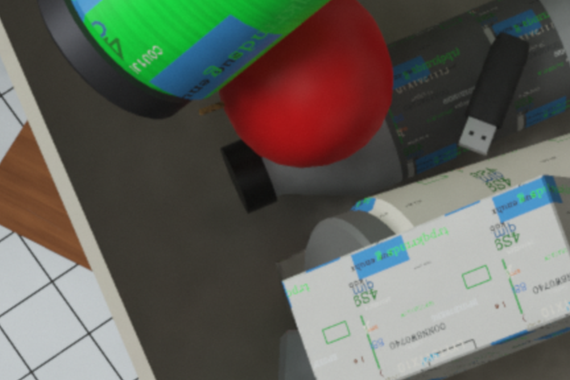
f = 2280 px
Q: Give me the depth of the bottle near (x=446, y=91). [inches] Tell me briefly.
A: 37 in or so.
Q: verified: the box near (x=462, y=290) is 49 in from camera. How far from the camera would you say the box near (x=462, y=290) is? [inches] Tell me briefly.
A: That's 49 in.
